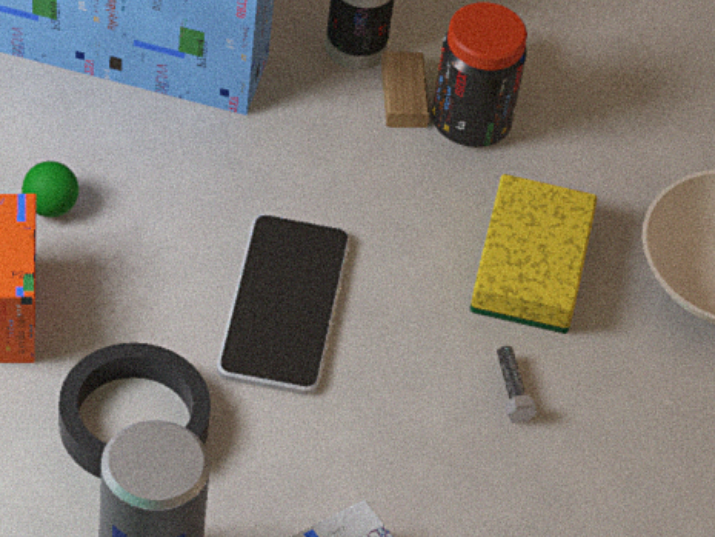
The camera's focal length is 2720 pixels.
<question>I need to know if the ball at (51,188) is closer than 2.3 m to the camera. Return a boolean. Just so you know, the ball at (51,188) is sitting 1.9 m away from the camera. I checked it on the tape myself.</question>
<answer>True</answer>
